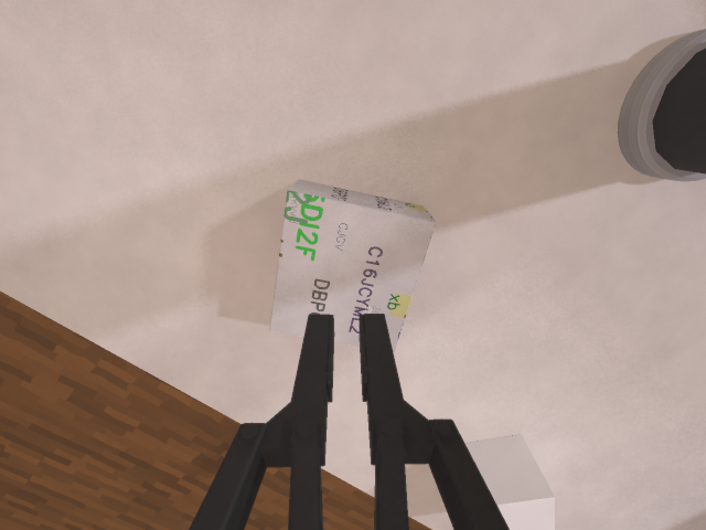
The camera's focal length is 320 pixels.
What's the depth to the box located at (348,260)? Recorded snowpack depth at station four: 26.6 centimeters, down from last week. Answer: About 21.2 centimeters.
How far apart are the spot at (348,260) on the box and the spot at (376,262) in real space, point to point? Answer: Around 1.9 centimeters.
